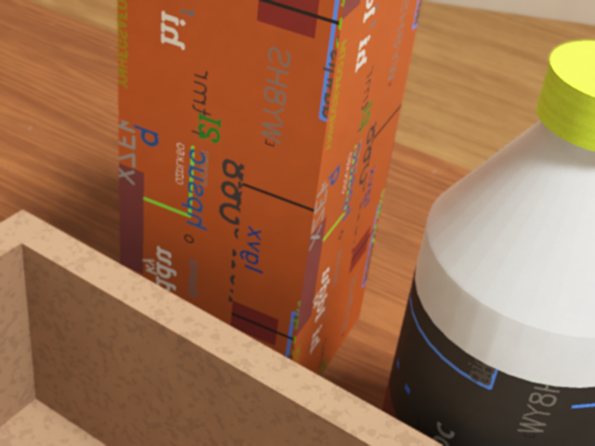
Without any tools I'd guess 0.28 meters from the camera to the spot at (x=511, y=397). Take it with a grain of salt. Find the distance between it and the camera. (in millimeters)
241 millimeters
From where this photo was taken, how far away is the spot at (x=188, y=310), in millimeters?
281 millimeters
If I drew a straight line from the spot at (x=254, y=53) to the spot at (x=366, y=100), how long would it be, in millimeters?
46 millimeters
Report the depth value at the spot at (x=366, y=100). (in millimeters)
291 millimeters
